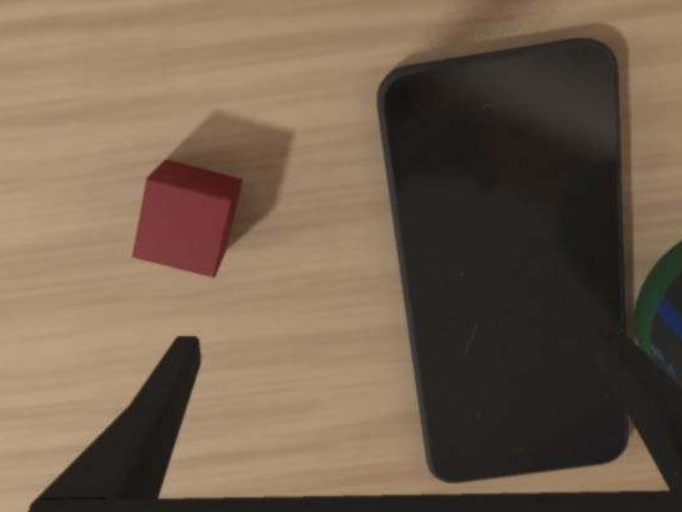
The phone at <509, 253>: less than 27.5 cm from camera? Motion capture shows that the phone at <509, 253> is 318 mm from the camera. No.
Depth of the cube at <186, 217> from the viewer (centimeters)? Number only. 28.9
